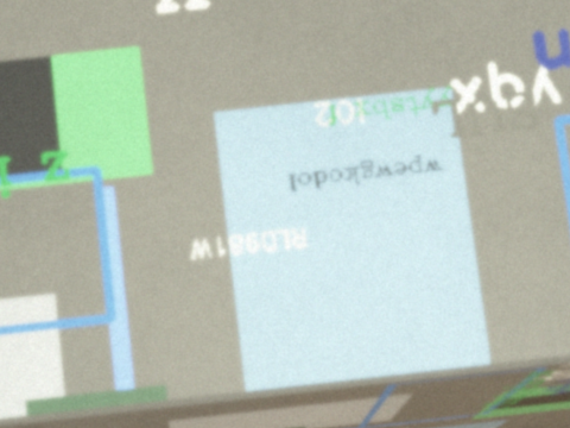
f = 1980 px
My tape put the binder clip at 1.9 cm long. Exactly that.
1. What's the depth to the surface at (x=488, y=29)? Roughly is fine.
24 cm
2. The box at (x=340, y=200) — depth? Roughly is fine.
24 cm
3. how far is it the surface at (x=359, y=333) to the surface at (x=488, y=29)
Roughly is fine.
4 cm
